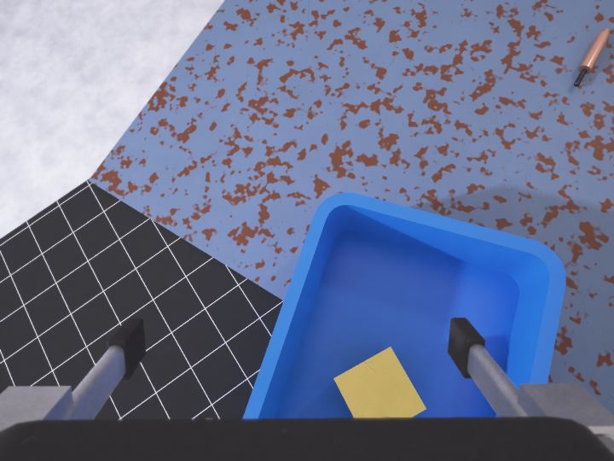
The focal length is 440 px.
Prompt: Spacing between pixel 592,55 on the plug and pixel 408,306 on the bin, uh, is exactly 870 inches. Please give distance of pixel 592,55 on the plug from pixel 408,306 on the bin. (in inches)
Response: I think there's been a mix-up: it looks like 8.5 inches, not 870 inches.

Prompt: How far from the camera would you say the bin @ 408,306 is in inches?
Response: 10.8 inches

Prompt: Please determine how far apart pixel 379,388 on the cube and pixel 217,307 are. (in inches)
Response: 4.8 inches

